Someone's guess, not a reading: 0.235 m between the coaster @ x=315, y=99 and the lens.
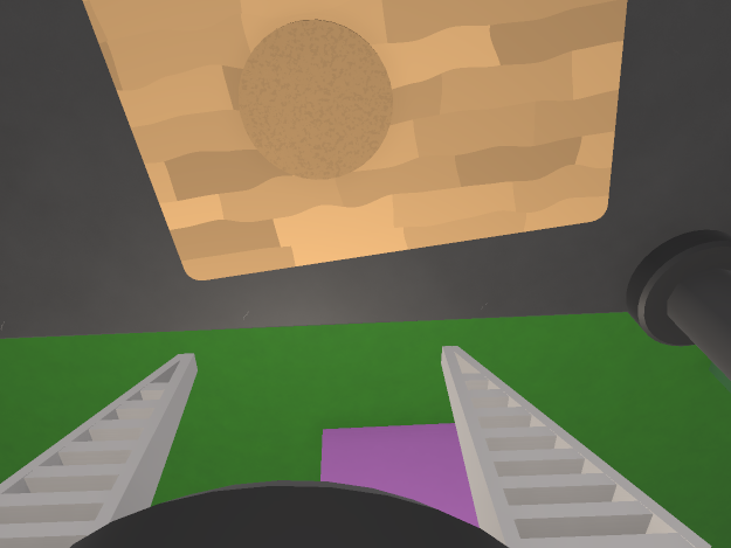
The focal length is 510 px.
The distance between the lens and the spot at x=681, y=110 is 0.32 m.
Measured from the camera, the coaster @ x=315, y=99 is 0.303 m away.
